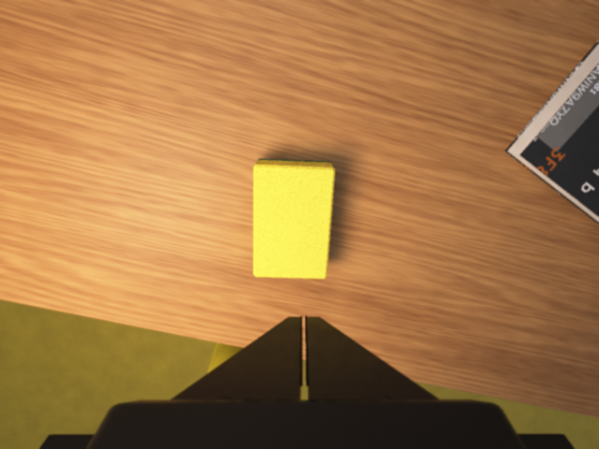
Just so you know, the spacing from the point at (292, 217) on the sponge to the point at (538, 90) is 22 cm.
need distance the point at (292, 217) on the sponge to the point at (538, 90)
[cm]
22
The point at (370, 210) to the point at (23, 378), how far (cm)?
122.9
